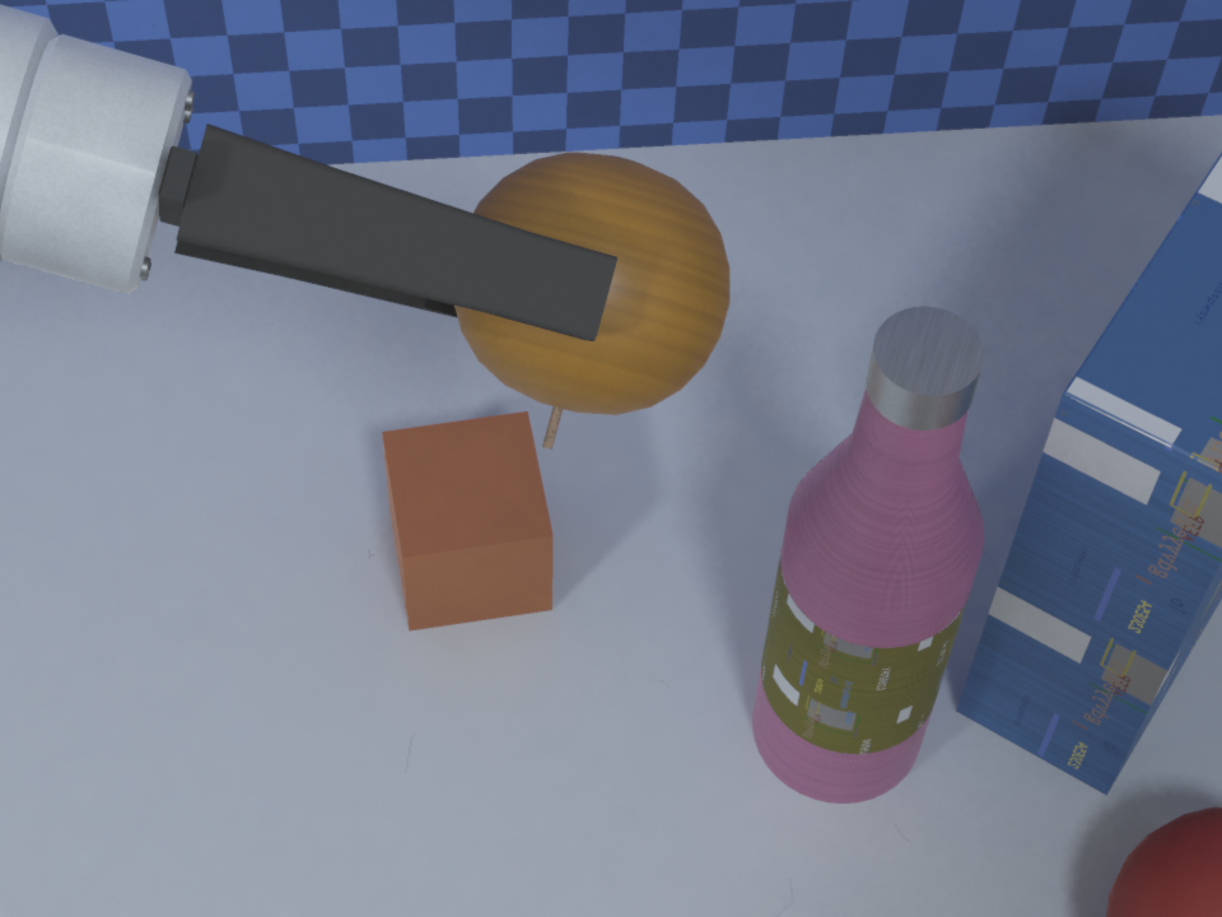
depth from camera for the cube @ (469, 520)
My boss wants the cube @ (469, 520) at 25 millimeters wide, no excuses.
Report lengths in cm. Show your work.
Physical span ≈ 5.4 cm
Edges: (394, 531), (546, 509)
Span in pixels = √((546 − 394)² + (531 − 509)²) = 154 px
Focal length ≈ 2360 px
Depth = focal length × physical span / span in pixels = 2360 × 5.4 / 154 = 82.8 cm
